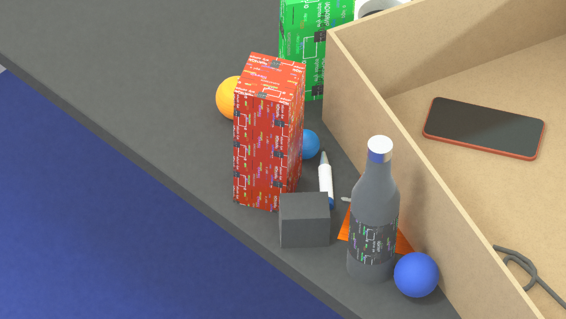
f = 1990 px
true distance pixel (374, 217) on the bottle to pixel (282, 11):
1.1 feet
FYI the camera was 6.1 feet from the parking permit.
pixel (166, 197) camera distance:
11.1 feet
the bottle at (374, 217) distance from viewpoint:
7.9 feet
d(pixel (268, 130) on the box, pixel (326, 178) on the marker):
0.5 feet
